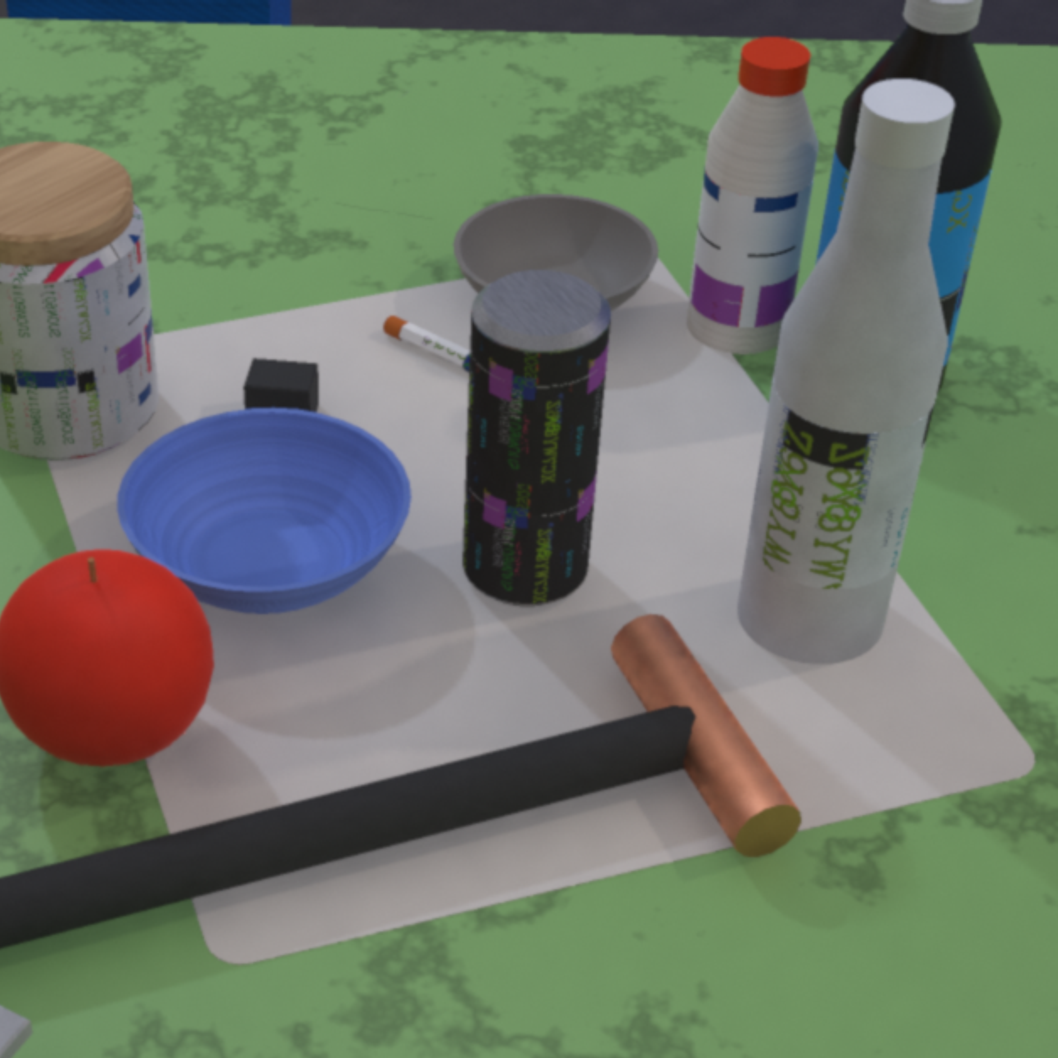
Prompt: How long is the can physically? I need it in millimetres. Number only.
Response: 138

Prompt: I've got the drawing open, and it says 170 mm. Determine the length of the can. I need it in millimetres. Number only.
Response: 170

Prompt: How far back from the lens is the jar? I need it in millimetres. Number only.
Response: 1089

